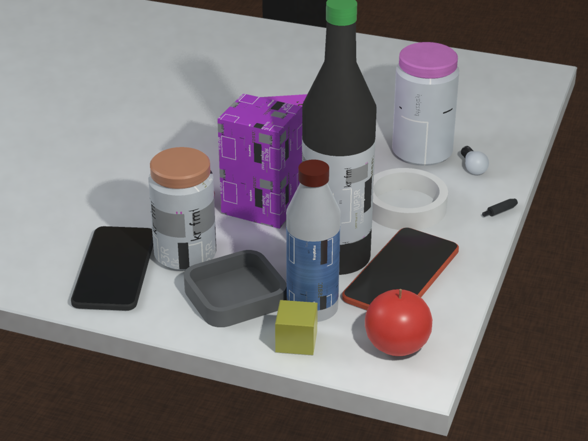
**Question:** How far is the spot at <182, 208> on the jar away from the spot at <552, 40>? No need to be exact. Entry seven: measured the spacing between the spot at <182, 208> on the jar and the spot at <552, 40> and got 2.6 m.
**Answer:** The straight-line distance between the spot at <182, 208> on the jar and the spot at <552, 40> is 2.6 m.

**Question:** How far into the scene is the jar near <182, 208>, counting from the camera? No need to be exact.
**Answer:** The jar near <182, 208> has a depth from the camera of 1.5 m.

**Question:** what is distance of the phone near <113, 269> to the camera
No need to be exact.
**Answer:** Seen from the camera, the phone near <113, 269> lies at a depth of 1.5 m.

